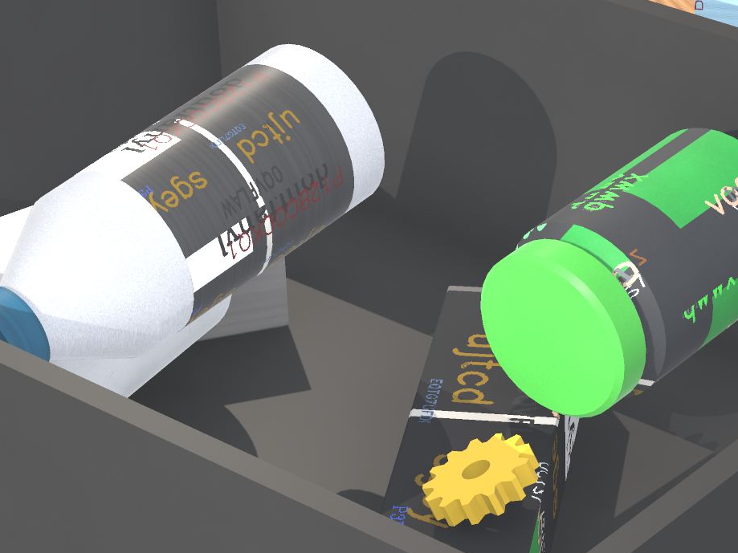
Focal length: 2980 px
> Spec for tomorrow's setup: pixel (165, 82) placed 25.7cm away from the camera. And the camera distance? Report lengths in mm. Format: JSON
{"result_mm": 1155}
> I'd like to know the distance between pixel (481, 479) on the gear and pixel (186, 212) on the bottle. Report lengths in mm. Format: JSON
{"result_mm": 123}
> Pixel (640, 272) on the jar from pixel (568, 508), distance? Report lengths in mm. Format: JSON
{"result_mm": 90}
